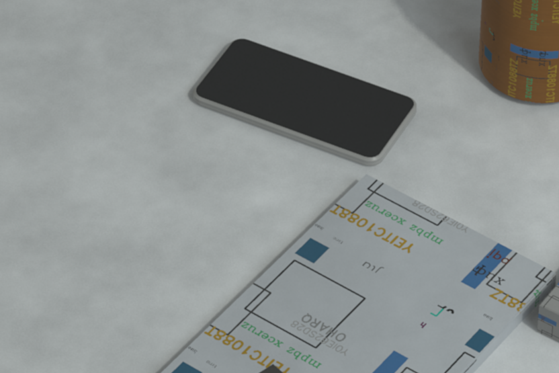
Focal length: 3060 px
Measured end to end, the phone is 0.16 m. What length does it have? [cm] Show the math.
Physical size ≈ 16.0 cm (your figure)
Answer: 16.0 cm
